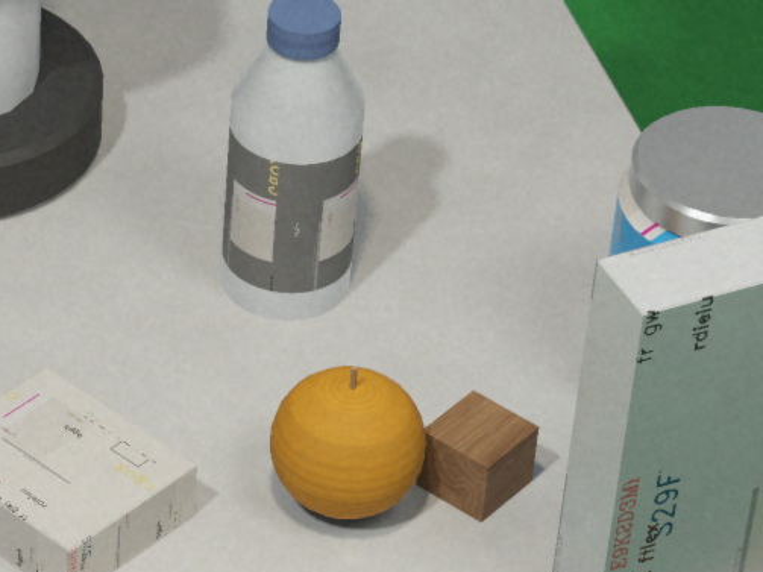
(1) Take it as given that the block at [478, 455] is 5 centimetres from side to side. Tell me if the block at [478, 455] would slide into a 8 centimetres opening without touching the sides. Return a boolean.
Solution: True
